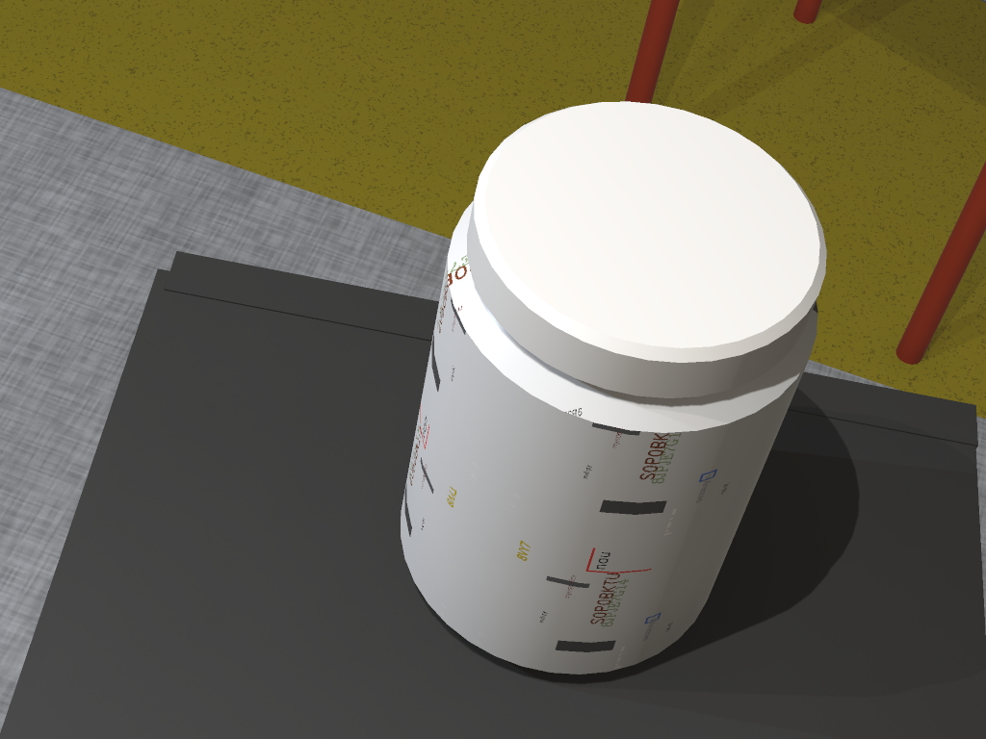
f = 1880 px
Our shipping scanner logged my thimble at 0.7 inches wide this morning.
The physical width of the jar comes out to 3 inches.
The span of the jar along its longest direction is 5.3 inches.
